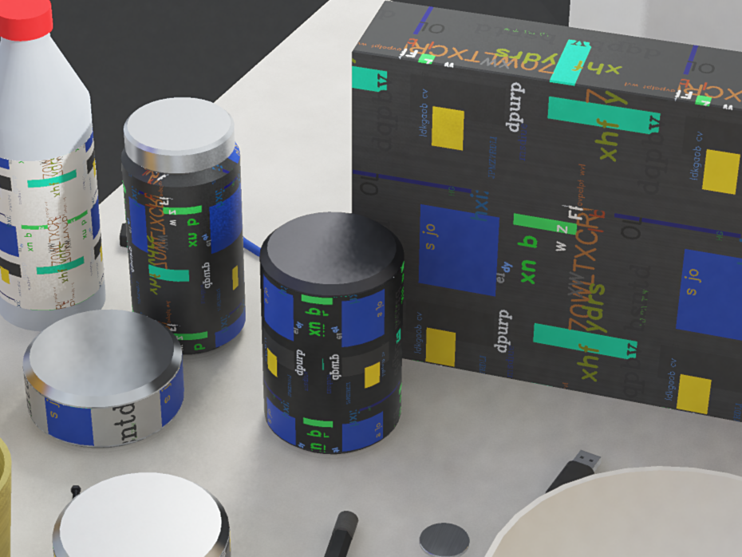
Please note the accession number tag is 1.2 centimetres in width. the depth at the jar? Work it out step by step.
Real span: about 6.3 cm
Opposite edges: (126, 227), (241, 223)
Apparent span = sqrt((241 - 126)^2 + (227 - 223)^2) = 115 px
Focal length: about 2040 px
Depth = focal length * real span / apparent span = 2040 * 6.3 / 115 = 111.8 cm
